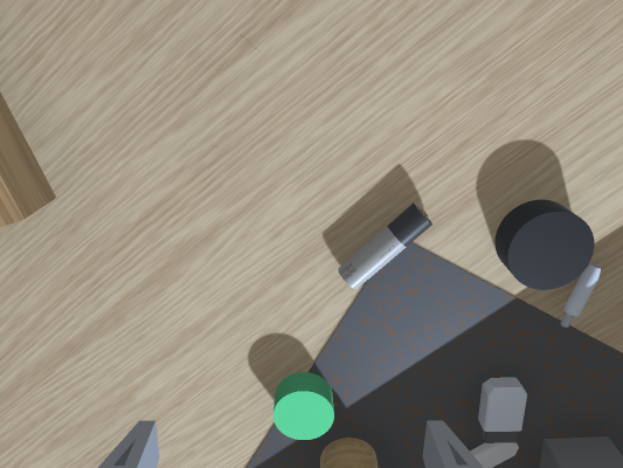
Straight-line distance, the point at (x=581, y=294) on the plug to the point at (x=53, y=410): 389 millimetres.
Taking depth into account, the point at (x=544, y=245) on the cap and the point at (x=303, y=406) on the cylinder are 192 millimetres apart.
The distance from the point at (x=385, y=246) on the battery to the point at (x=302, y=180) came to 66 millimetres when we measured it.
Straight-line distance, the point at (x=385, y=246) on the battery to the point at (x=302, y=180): 66 millimetres.
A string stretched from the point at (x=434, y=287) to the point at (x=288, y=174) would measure 125 millimetres.
